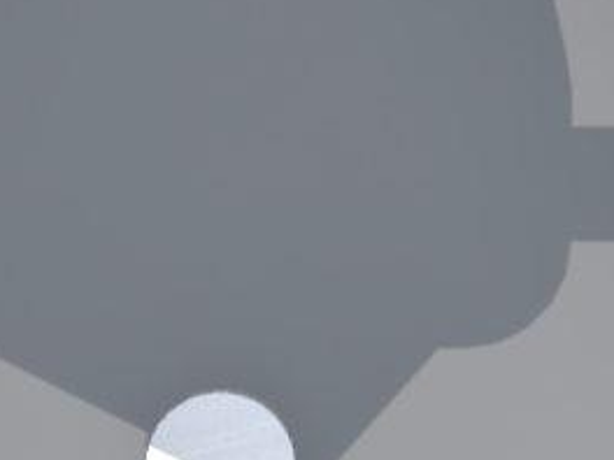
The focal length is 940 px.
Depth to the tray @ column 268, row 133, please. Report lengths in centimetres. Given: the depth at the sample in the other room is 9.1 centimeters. 11.6 centimeters
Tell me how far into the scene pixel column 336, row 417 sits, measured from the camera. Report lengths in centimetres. 12.1 centimeters
